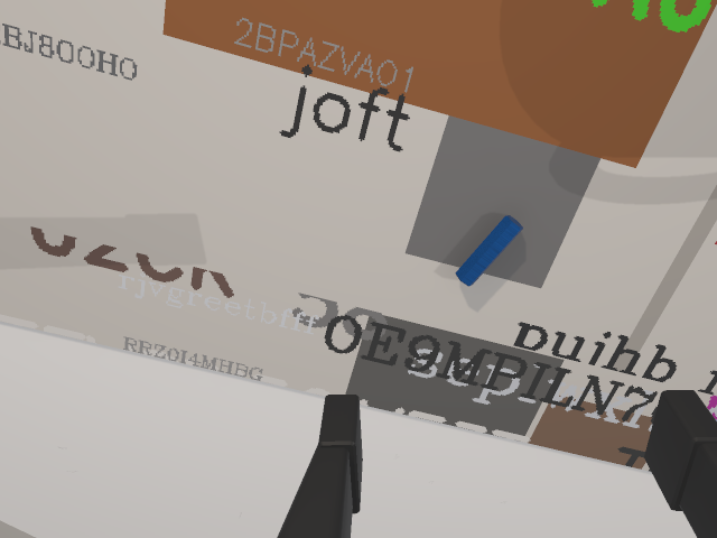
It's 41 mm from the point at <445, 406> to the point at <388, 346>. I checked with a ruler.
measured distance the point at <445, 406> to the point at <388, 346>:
41 mm.
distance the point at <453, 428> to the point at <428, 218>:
107 mm.
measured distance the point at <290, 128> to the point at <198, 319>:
93 mm.
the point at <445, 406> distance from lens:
254 mm.
